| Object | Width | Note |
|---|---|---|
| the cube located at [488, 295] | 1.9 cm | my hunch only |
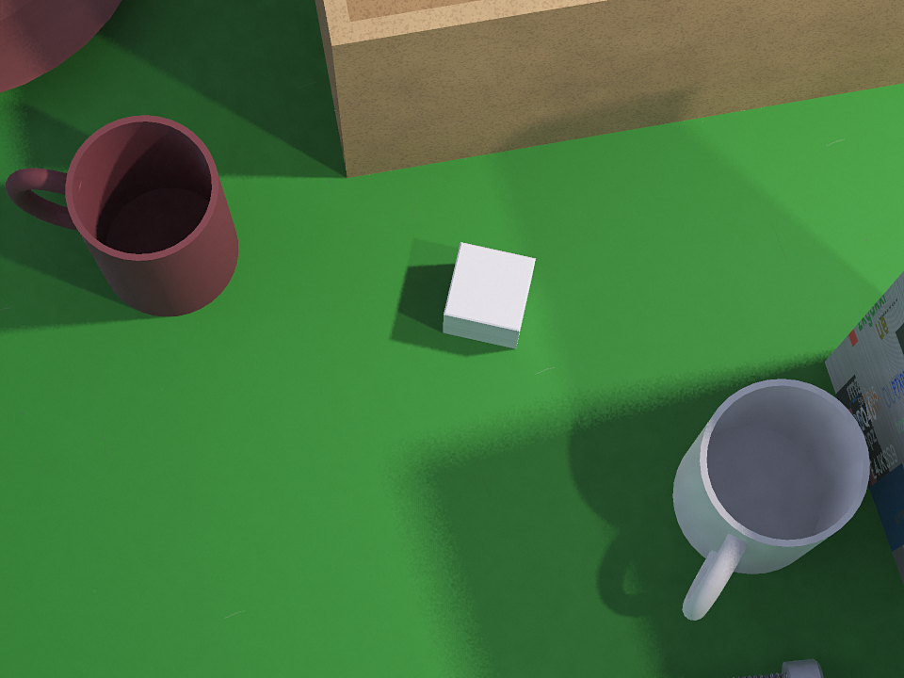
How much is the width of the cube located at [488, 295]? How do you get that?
Distance from the camera ≈ 92.1 cm
Endpoints: (450, 287), (526, 303)
Size in the image = √((526 - 450)² + (303 - 287)²) = 78 px
Focal length ≈ 1950 px
Real size = distance from the camera · size in the image / focal length = 92.1 · 78 / 1950 = 3.7 cm
